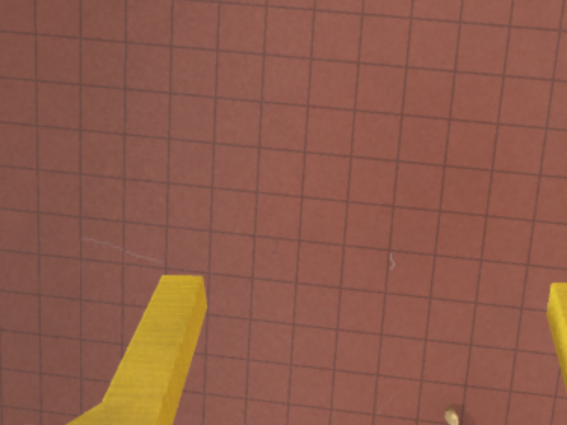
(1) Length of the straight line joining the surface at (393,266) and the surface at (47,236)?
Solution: 10.8 centimetres
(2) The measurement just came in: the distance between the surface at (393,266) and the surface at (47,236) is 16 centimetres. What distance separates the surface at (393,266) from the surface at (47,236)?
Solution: 16 centimetres
